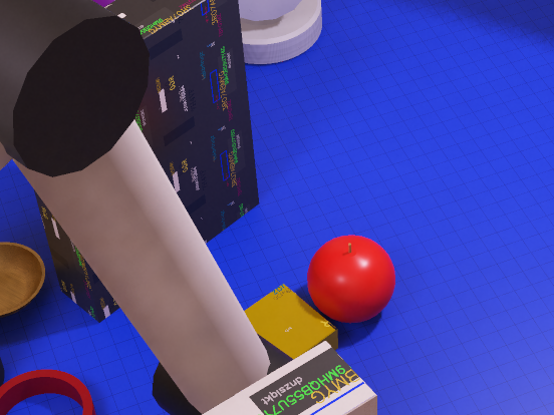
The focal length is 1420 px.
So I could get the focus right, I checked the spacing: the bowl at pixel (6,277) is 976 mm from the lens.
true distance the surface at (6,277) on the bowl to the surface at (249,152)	185 mm.
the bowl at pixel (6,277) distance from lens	976 mm.
